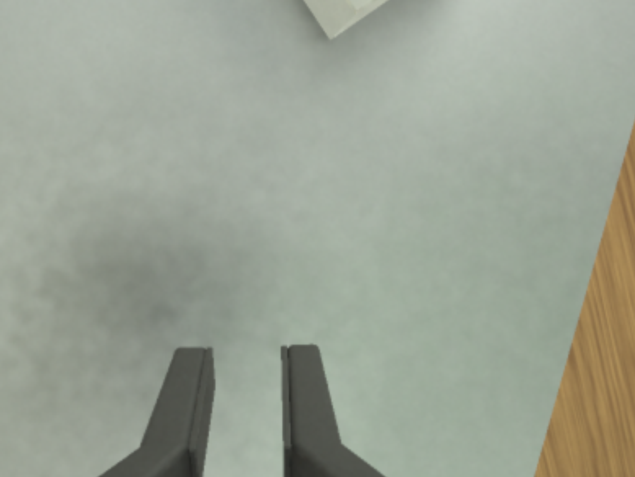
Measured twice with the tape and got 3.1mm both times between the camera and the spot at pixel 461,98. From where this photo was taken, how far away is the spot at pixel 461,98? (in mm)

That 3.1mm doesn't fit this picture. I'd estimate 197mm.

